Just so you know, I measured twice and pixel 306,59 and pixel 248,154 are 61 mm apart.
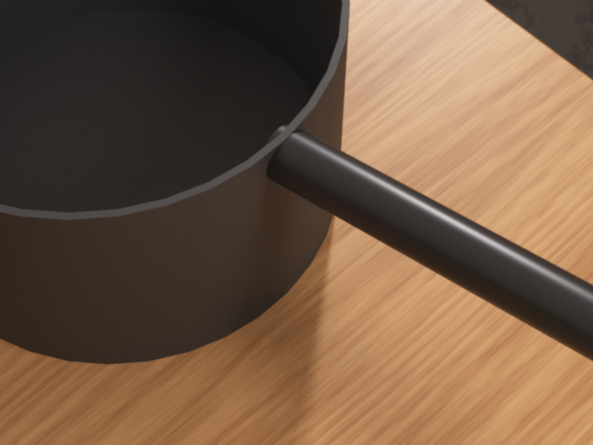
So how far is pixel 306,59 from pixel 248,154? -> 61 mm
